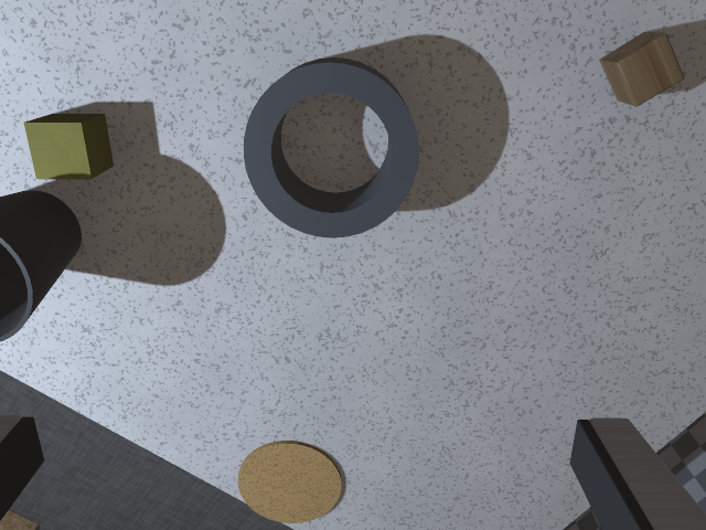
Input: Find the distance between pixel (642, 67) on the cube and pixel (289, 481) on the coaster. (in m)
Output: Looks like 0.433m.
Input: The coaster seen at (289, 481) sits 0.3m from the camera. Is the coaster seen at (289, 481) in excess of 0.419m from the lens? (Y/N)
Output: N
